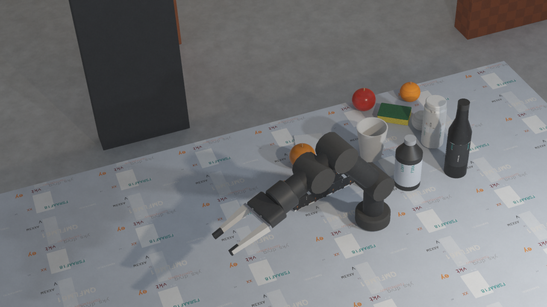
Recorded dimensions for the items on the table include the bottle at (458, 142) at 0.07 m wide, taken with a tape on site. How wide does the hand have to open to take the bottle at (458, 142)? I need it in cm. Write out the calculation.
Real size ≈ 7.0 cm, as given
So the width is 7.0 cm.
